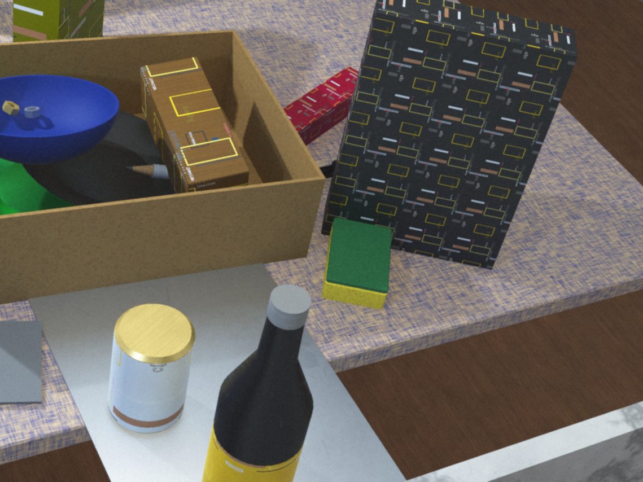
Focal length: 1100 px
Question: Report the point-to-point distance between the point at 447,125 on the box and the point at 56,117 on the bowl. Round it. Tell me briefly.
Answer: roughly 45 centimetres

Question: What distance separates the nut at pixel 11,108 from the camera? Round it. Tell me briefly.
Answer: About 123 centimetres.

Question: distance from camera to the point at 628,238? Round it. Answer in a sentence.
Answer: That's 143 centimetres.

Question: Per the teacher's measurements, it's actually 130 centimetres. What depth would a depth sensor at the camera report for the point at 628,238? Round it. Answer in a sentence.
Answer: The camera is 130 centimetres from the point at 628,238.

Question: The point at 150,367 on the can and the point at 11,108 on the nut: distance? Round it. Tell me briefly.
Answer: Straight line: 37 centimetres.

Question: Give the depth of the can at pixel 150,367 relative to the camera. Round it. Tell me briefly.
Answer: Depth: 90 centimetres.

